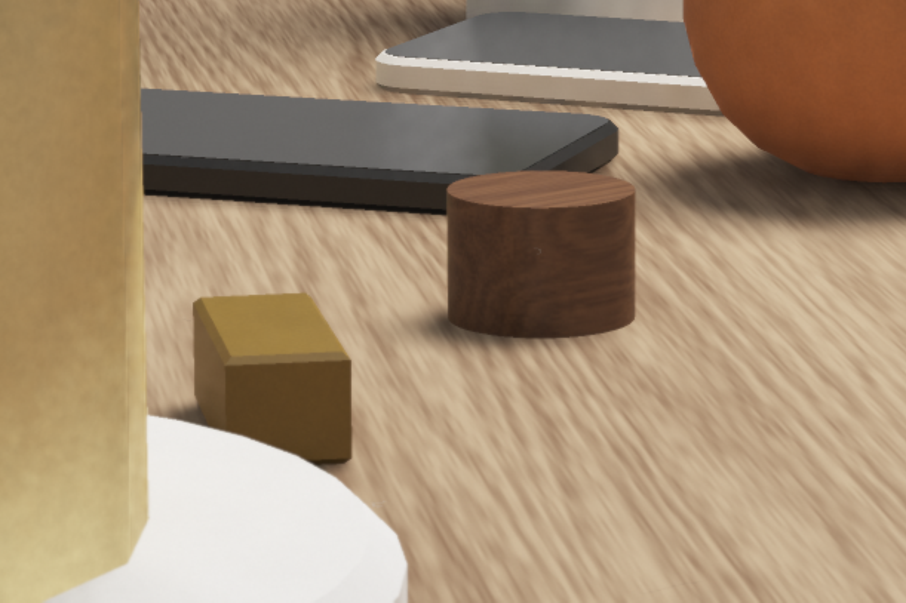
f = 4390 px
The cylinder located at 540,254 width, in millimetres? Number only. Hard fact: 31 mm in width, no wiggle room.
31
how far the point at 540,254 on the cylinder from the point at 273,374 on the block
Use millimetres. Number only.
92
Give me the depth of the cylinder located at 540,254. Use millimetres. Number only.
726
